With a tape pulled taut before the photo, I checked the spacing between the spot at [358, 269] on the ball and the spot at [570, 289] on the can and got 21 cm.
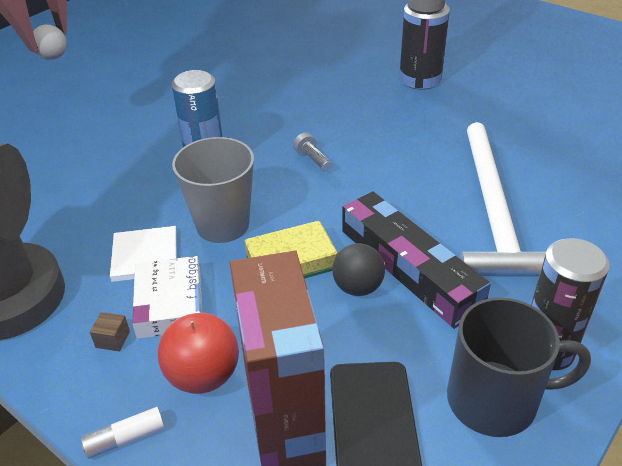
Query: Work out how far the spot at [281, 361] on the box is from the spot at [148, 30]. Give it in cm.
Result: around 91.2 cm
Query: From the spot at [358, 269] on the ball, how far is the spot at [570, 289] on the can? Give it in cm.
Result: 21 cm
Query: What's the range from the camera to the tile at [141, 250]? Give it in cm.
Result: around 79.1 cm
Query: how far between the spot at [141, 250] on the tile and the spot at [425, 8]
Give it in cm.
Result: around 52.2 cm
